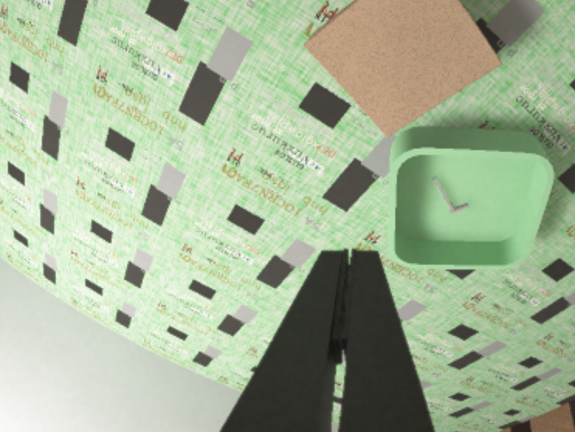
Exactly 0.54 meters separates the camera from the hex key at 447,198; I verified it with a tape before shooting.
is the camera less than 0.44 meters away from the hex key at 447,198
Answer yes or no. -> no
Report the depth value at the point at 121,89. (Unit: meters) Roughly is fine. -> It's 0.56 meters away.
